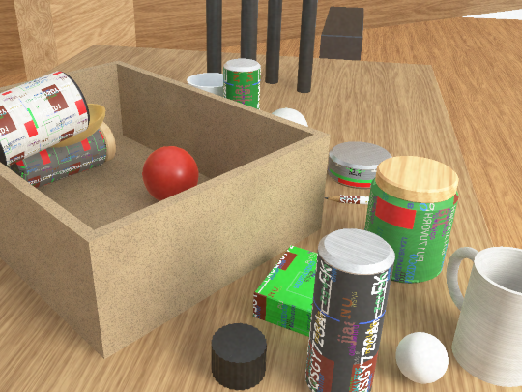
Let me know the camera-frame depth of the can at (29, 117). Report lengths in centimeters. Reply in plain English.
About 58.6 cm from the camera.

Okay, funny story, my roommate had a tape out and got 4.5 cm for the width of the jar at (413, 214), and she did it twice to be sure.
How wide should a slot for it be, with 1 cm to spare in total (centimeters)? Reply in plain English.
That comes to 5.5 cm.

